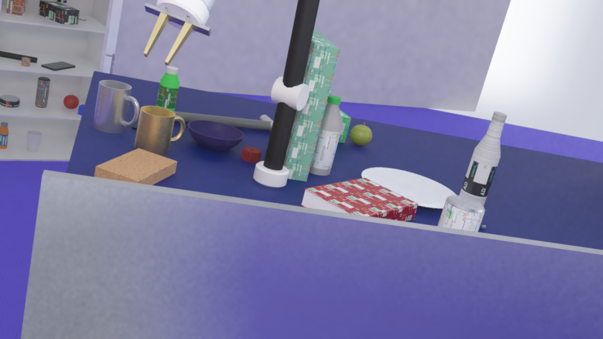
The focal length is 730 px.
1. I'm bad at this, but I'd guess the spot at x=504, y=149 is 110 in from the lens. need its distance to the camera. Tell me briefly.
I'd estimate 92.5 in.
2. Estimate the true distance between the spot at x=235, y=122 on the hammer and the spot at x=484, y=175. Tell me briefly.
About 24.7 in apart.
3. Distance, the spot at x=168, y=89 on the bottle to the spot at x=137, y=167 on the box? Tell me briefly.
I get 19.1 in.
